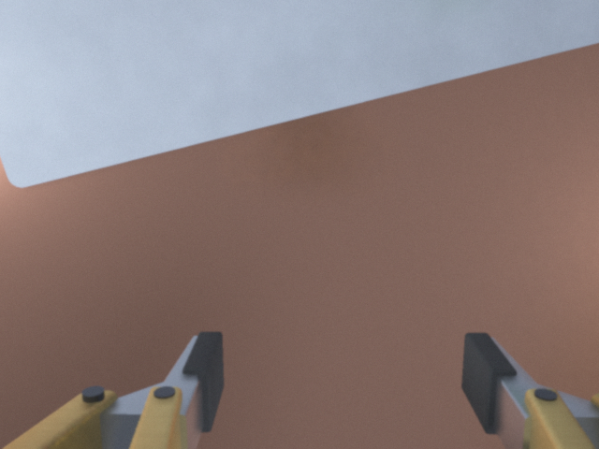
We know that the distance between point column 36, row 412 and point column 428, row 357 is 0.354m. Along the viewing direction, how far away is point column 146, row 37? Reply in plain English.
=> The depth at point column 146, row 37 is 0.45m.
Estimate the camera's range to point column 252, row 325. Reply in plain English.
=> The distance between the lens and point column 252, row 325 is 0.503m.
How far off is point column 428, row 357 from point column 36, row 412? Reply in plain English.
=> The vector from point column 36, row 412 to point column 428, row 357 has a length of 0.354m.
